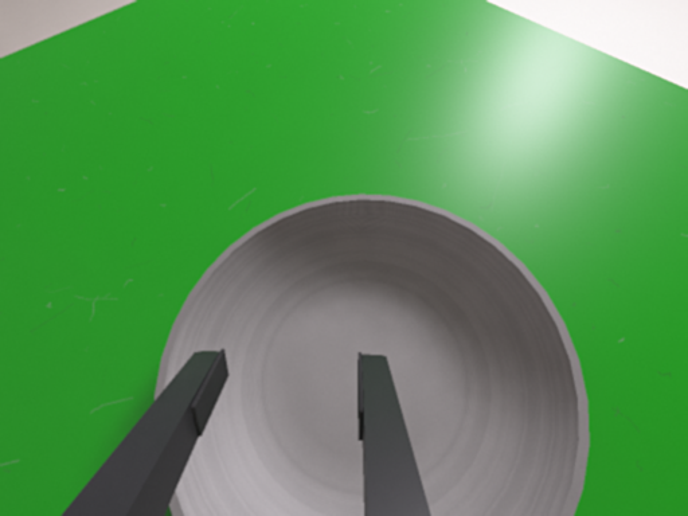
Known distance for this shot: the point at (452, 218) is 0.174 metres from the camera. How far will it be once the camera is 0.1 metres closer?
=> 0.074 metres.
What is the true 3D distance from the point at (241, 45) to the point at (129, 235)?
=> 0.212 metres.
